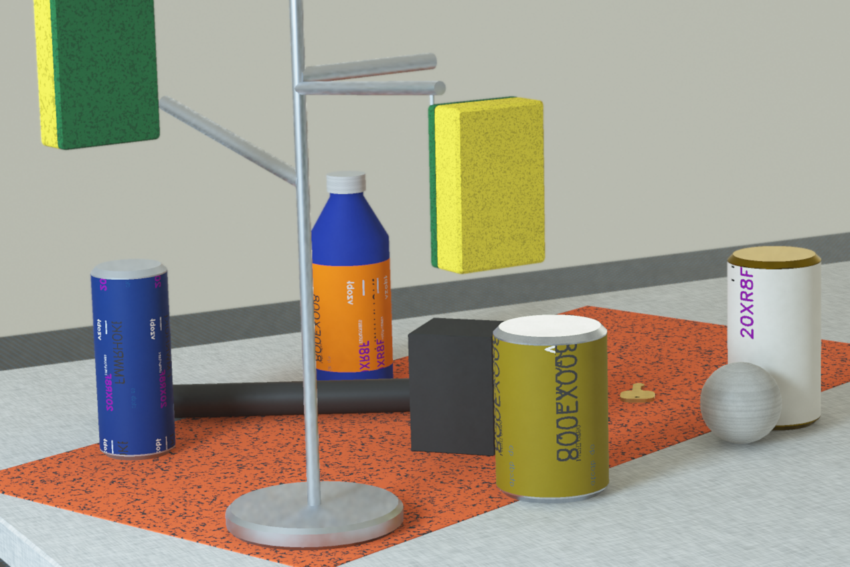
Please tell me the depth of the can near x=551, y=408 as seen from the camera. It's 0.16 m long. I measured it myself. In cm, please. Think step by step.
Real size ≈ 16.0 cm, as given
Opposite edges: (549, 314), (552, 502)
Size in the image = √((552 - 549)² + (502 - 314)²) = 188 px
Focal length ≈ 2580 px
Depth = focal length · real size / size in the image = 2580 · 16.0 / 188 = 219.6 cm
